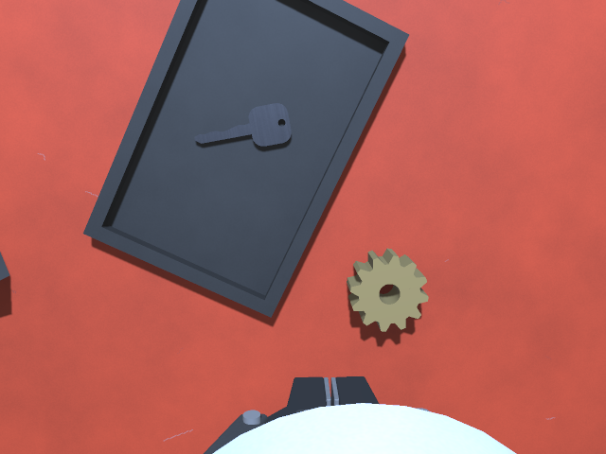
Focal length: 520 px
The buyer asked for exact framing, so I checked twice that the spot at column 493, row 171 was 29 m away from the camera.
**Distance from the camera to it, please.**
I think there's been a mix-up: it looks like 29 cm, not 29 m.

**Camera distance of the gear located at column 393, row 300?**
about 29 cm

